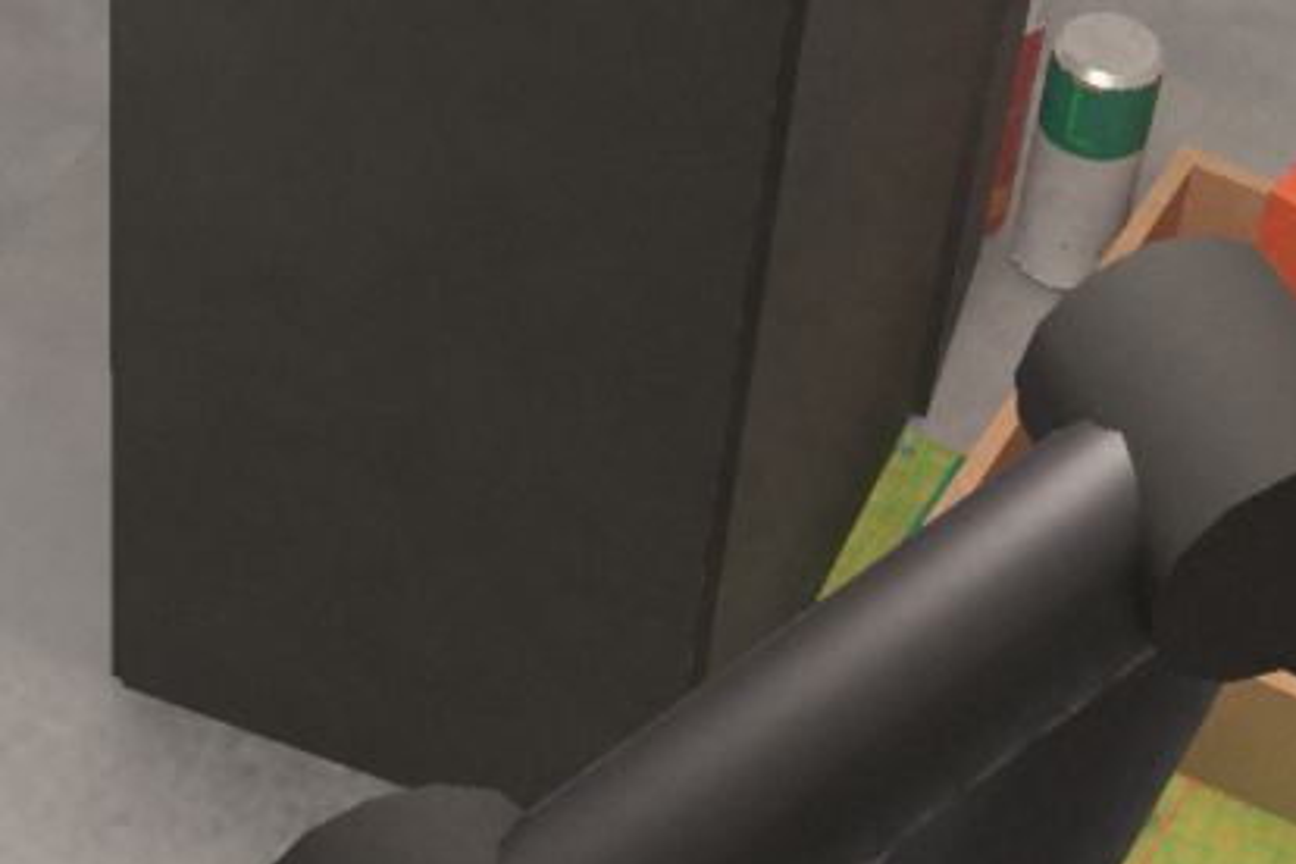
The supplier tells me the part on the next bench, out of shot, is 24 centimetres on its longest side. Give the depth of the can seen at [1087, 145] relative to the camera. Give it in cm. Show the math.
Physical size ≈ 13.7 cm
Edge pixels: (1055, 286), (1117, 18)
Size in the image = sqrt((1117 - 1055)^2 + (286 - 18)^2) = 275 px
Focal length ≈ 4280 px
Distance from the camera = focal length * physical size / size in the image = 4280 * 13.7 / 275 = 213.2 cm
